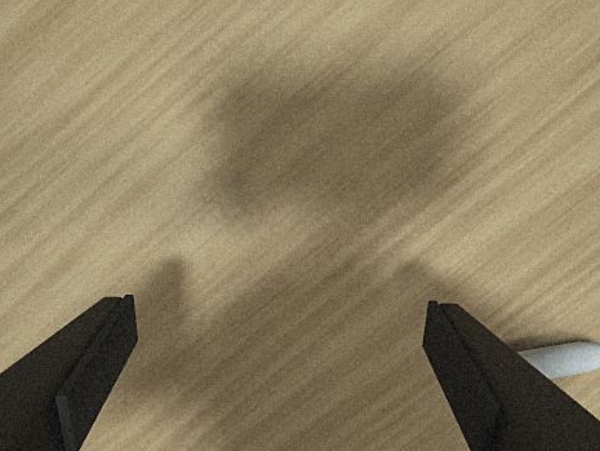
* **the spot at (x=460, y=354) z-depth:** 8.7 cm.
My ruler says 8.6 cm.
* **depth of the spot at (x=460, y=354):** 8.6 cm.
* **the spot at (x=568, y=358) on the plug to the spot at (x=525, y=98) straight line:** 8.4 cm.
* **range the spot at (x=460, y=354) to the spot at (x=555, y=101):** 10.3 cm.
